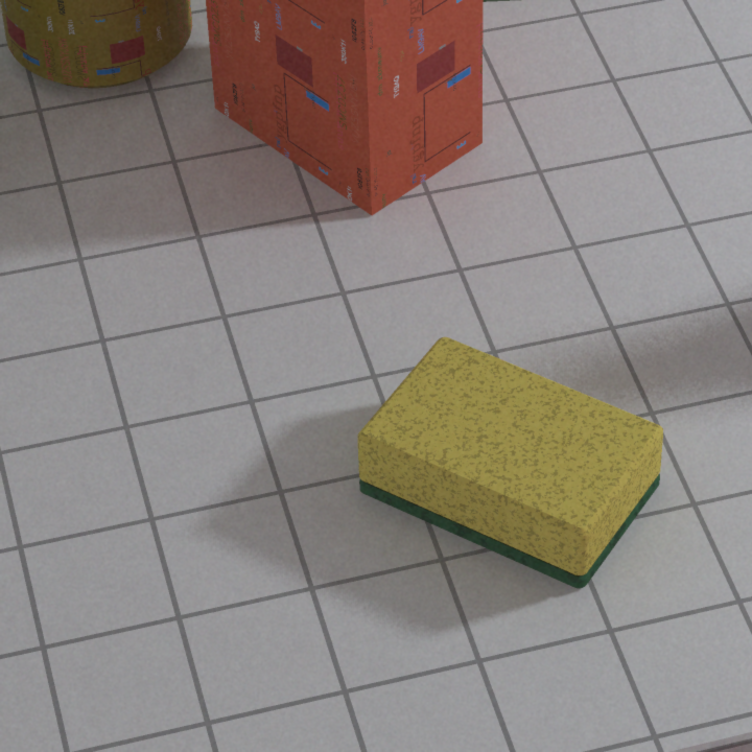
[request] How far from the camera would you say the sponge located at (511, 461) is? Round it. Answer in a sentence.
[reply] The z-distance from the camera to the sponge located at (511, 461) is 95cm.
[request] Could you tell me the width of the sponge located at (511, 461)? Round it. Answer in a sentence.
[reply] The sponge located at (511, 461) has a width of 7cm.
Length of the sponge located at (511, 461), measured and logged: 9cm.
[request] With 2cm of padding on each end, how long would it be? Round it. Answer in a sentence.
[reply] That would be 13cm.
